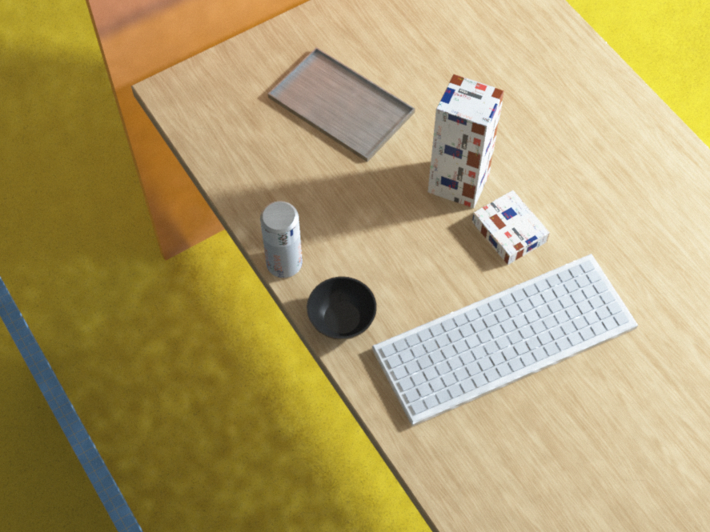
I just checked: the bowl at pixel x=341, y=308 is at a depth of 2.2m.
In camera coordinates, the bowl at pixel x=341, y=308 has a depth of 2.2m.
